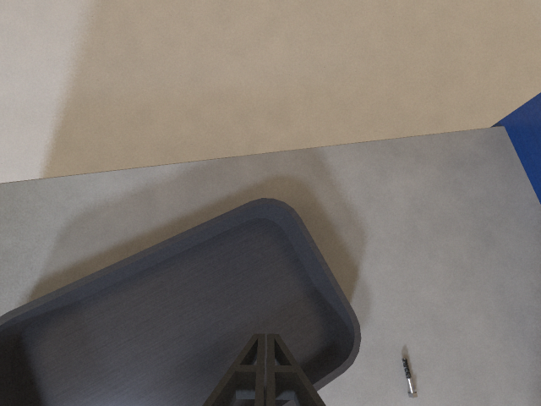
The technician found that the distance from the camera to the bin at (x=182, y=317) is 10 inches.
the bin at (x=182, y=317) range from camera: 10 inches
